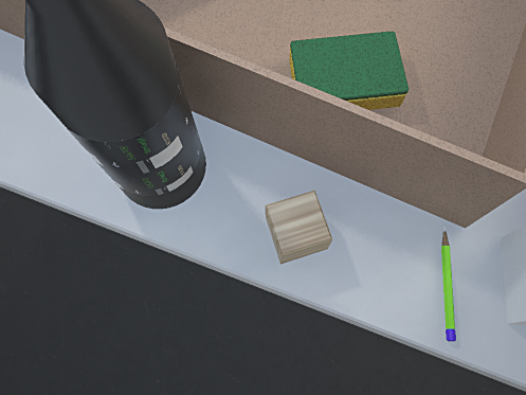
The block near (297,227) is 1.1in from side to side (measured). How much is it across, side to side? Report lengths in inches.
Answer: 1.1in
